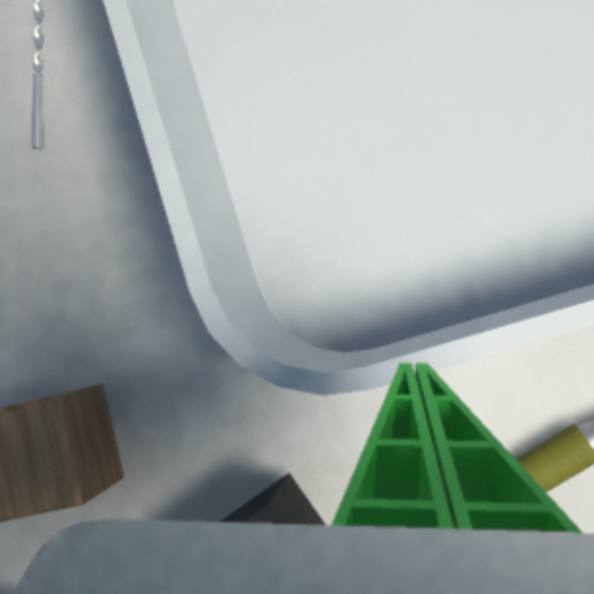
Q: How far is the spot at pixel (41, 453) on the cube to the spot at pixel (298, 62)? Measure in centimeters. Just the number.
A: 15.9
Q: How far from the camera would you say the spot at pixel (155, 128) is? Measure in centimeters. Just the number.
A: 19
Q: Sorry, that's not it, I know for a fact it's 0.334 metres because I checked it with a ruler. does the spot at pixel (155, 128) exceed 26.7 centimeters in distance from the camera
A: Yes.
